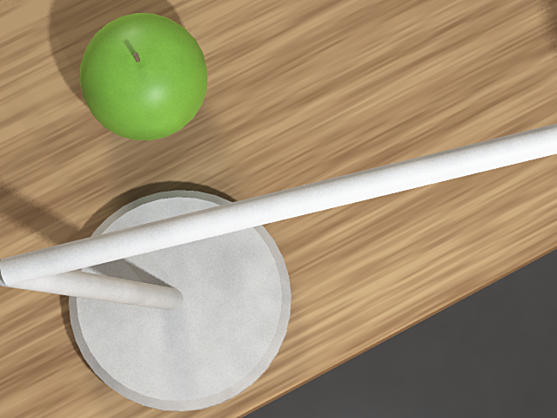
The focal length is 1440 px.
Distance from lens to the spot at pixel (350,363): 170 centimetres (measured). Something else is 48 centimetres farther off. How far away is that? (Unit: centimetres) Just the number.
218
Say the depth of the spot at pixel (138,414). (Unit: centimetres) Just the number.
79.6
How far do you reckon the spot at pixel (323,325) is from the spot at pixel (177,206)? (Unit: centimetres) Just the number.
10.5
